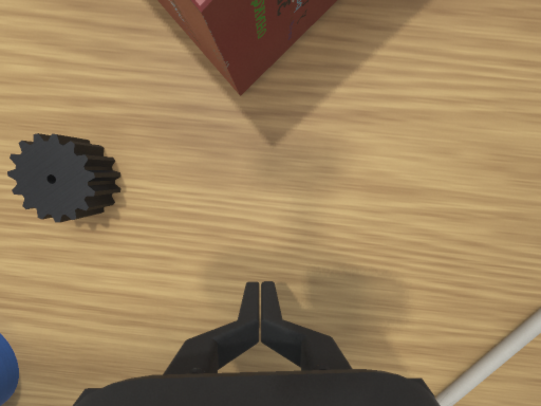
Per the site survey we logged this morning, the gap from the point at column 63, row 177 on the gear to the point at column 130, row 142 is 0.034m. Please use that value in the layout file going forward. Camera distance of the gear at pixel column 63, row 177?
0.101m.
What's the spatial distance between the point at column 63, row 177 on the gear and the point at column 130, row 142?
0.034m
